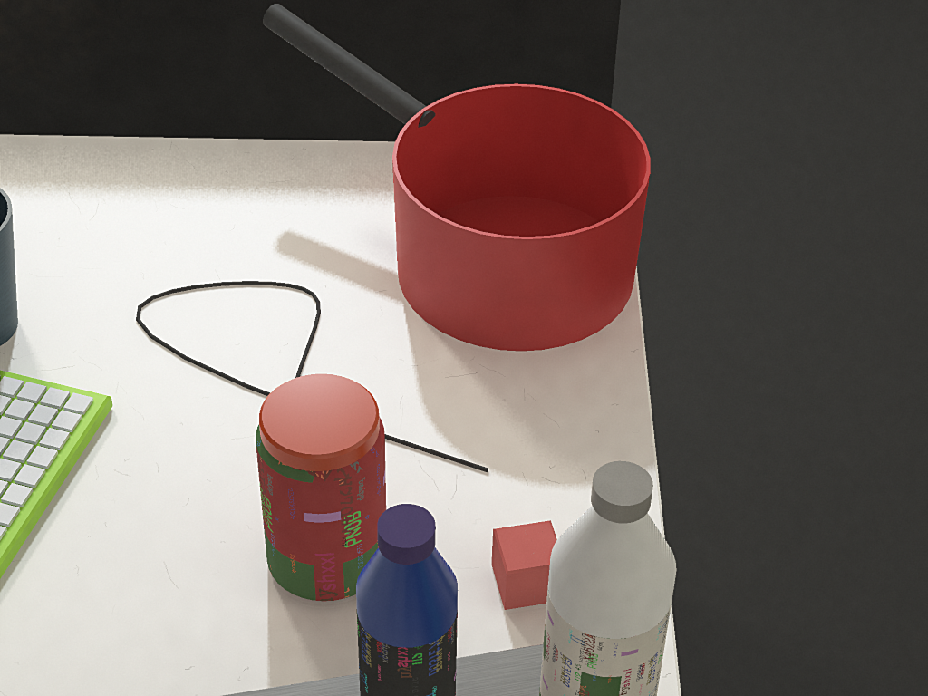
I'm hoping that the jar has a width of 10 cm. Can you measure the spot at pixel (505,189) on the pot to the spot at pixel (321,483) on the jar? 47.4 cm.
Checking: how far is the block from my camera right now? 112.2 cm.
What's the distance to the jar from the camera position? 106 cm.
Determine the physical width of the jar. 8 cm.
